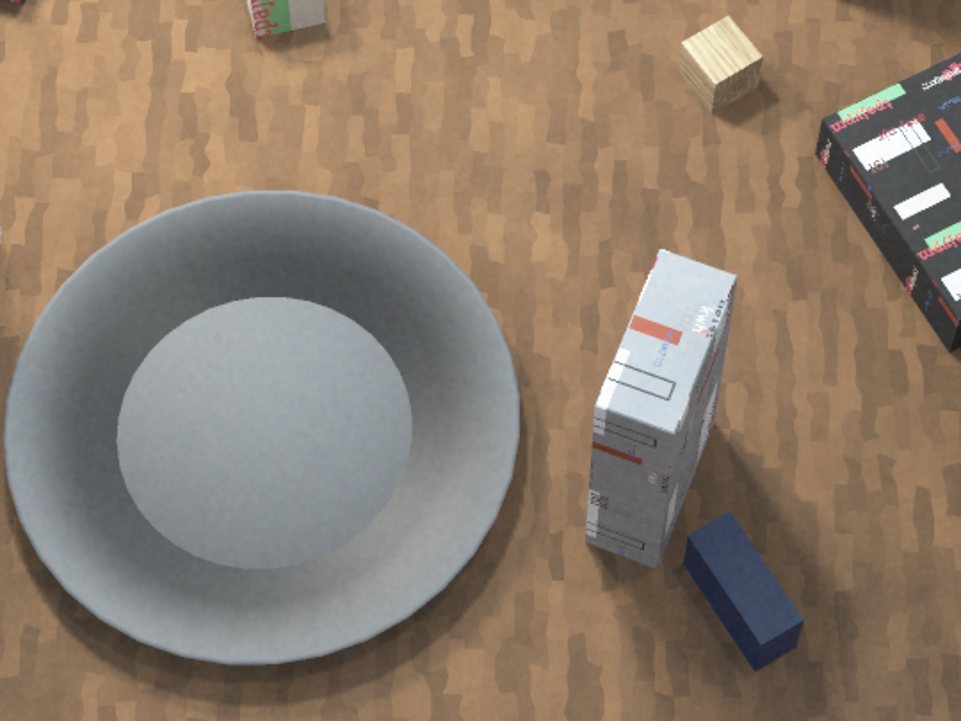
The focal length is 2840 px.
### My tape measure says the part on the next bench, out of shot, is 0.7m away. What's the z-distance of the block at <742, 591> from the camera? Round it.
Roughly 1.4m.

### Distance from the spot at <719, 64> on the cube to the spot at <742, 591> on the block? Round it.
Roughly 0.3m.

